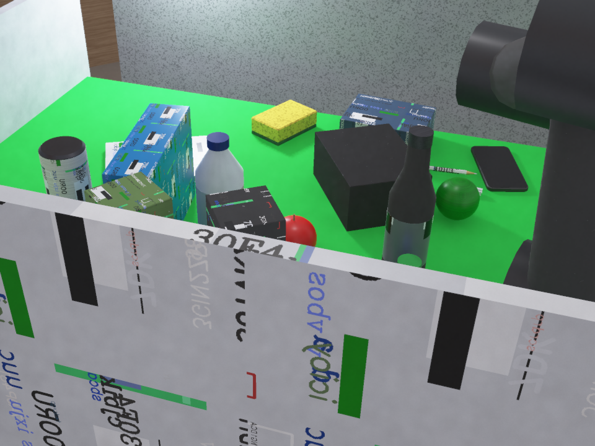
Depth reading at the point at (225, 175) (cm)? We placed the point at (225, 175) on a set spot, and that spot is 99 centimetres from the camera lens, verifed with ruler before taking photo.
99 centimeters
